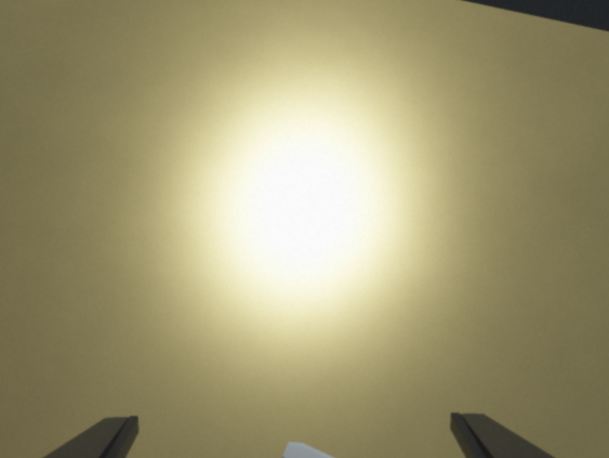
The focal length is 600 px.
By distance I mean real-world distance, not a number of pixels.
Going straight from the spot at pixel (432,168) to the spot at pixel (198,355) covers 0.172 m.
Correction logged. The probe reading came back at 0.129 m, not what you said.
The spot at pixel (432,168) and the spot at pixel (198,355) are 0.129 m apart.
